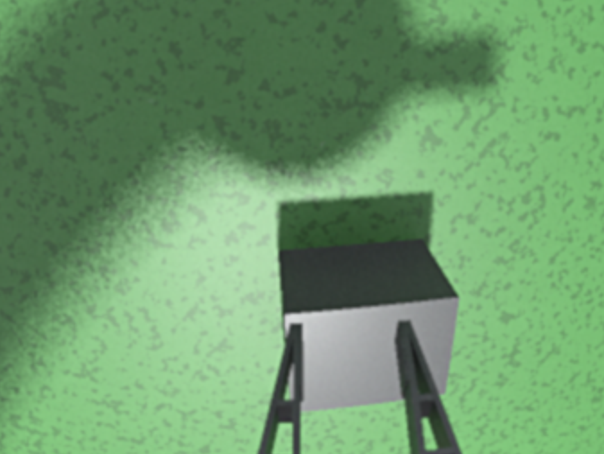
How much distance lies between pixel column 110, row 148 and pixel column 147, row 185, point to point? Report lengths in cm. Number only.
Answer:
2
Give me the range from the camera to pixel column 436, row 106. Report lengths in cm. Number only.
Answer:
19.5
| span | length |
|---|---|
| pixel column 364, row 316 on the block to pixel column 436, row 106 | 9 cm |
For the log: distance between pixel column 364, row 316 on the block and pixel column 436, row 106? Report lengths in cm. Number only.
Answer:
9
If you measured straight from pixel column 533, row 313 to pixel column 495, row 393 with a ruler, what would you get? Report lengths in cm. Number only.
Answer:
5.7
